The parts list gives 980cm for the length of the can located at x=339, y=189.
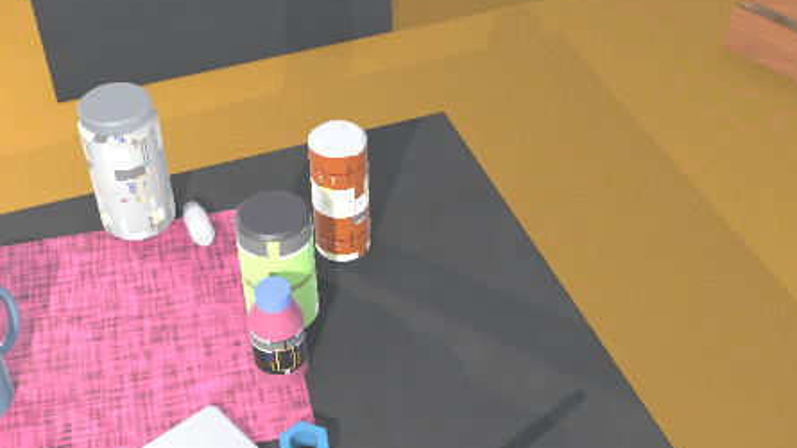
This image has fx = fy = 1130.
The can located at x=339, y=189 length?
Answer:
980cm can't be right. It looks like about 13.7cm.
